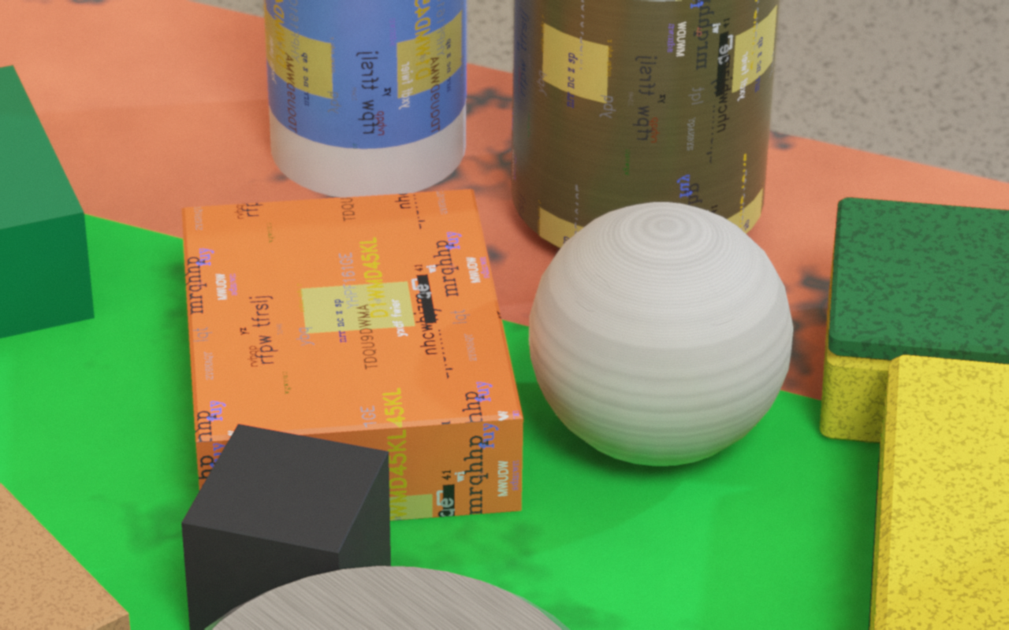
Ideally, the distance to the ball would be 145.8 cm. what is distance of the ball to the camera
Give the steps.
Real size ≈ 5.6 cm
Edge pixels: (554, 257), (768, 410)
Apparent size = √((768 - 554)² + (410 - 257)²) = 263 px
Focal length ≈ 2770 px
Depth = focal length × real size / apparent size = 2770 × 5.6 / 263 = 59.0 cm
